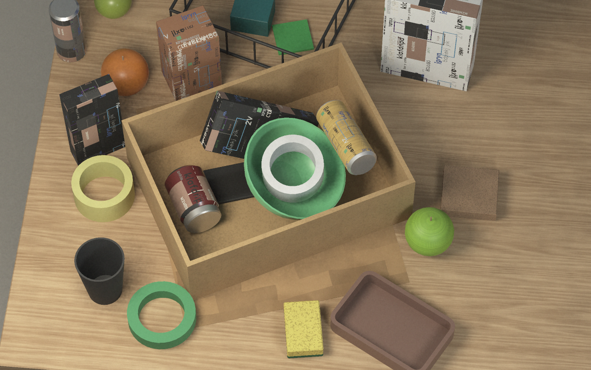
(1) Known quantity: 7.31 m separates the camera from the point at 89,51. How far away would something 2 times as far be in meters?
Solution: 14.62 m
